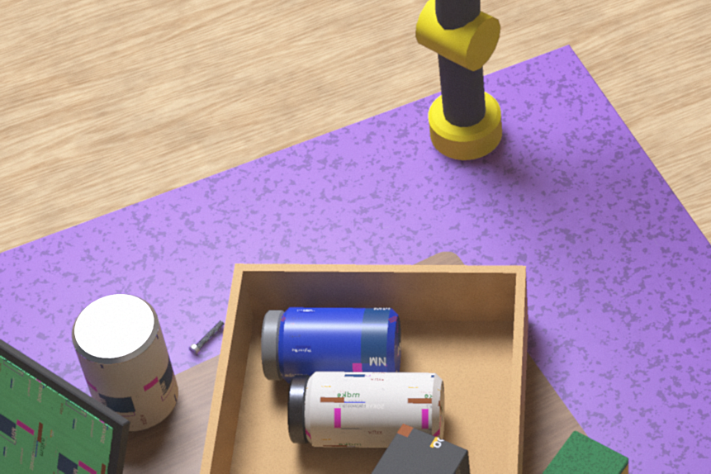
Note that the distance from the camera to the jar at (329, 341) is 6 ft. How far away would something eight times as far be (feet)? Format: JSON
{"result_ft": 48}
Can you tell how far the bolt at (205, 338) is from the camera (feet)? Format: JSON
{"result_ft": 6}
